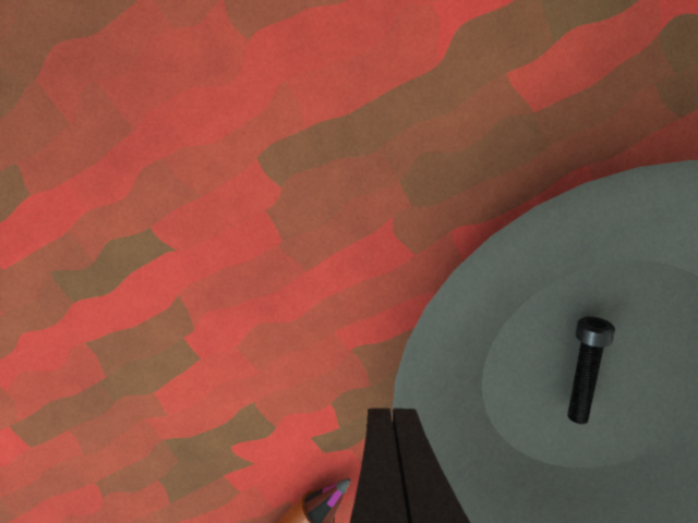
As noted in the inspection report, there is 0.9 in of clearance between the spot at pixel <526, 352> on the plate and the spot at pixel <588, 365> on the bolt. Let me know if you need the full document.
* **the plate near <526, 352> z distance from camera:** 6.9 in
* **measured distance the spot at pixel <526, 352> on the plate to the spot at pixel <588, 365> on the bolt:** 0.9 in
